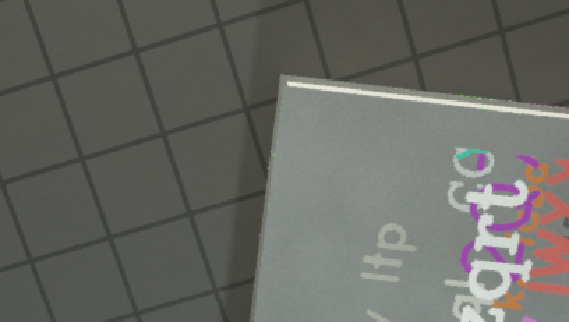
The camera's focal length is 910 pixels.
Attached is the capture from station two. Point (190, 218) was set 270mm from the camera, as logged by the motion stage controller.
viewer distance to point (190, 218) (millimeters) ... 270
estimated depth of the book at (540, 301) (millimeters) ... 252
